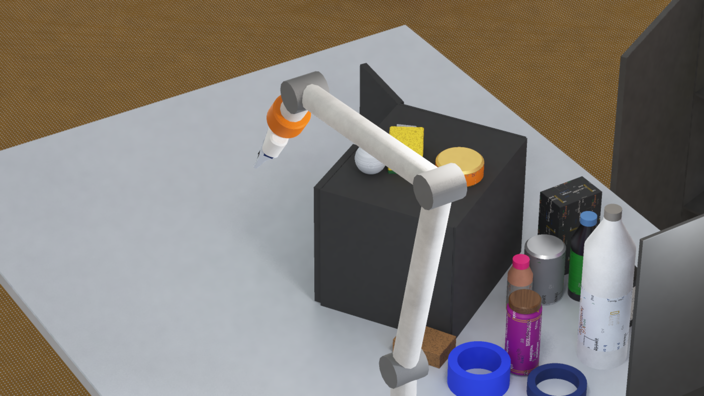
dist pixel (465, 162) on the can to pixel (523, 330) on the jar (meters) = 0.32
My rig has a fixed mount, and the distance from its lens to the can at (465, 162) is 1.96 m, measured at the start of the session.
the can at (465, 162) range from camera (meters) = 1.96
